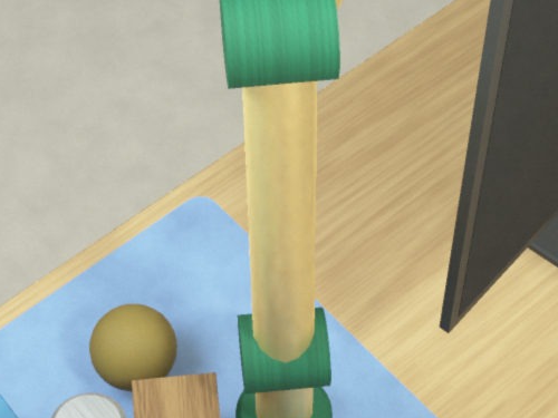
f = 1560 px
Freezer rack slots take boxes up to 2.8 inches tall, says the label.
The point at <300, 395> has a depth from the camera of 43 inches.
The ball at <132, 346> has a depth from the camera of 45 inches.
